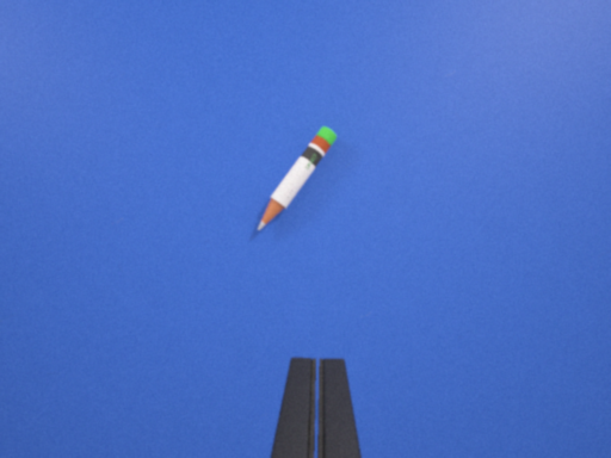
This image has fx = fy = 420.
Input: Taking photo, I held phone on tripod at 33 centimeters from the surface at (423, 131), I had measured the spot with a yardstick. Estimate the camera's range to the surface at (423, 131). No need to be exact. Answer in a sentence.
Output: Along the camera's viewing axis, the surface at (423, 131) is 33 centimeters out.
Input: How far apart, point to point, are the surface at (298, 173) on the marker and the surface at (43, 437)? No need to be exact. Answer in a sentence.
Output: Measured in 3D, the distance from the surface at (298, 173) on the marker to the surface at (43, 437) is 27 centimeters.
